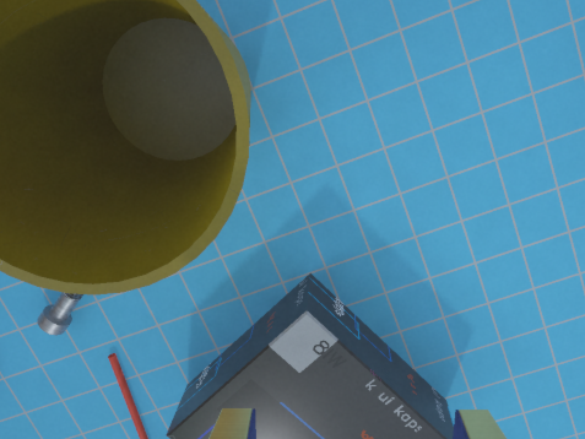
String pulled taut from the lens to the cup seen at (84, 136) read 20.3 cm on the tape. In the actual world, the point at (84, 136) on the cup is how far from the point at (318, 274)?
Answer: 10.7 cm
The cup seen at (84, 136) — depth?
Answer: 20.3 cm
